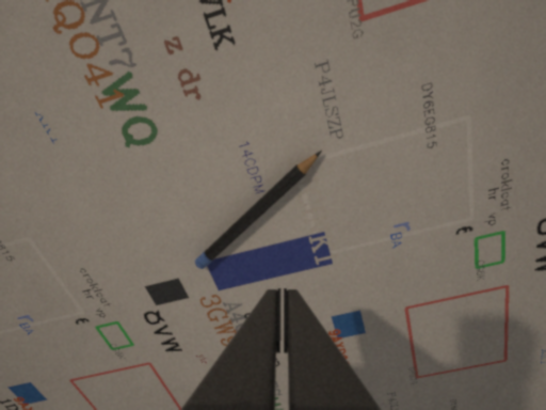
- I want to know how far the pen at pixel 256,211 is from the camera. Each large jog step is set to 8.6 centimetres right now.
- 18.9 centimetres.
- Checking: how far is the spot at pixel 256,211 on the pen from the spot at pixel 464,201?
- 11.5 centimetres.
